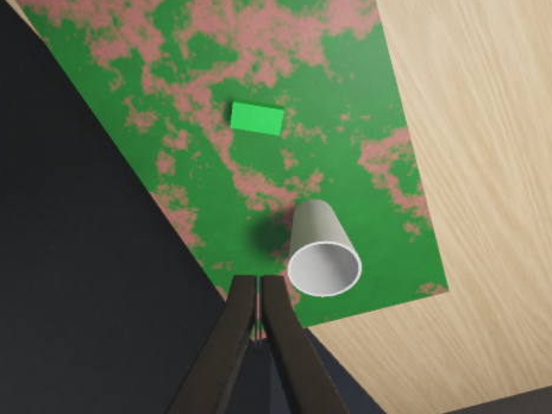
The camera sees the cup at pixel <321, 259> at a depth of 40.2 cm.
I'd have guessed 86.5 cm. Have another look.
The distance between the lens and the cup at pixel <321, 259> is 40.2 cm.
